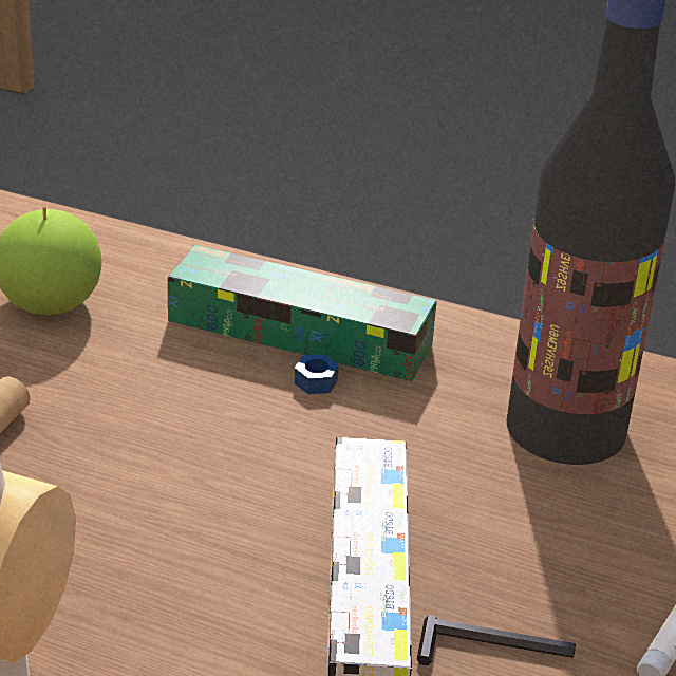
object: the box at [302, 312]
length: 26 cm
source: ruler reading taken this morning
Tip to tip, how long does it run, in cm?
Along its longest axis, the box at [302, 312] measures 26 cm.

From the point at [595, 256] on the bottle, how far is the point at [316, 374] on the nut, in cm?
A string stretched from the point at [595, 256] on the bottle to the point at [316, 374] on the nut would measure 30.2 cm.

